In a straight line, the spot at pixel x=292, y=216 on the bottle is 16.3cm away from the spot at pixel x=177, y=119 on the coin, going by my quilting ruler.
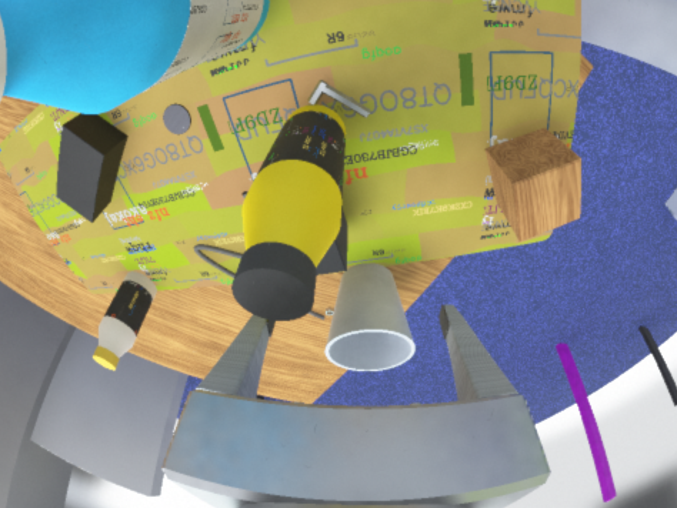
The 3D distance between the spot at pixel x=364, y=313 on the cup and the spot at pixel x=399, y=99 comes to 16.5cm.
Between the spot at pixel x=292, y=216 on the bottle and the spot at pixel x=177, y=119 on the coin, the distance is 16.3cm.
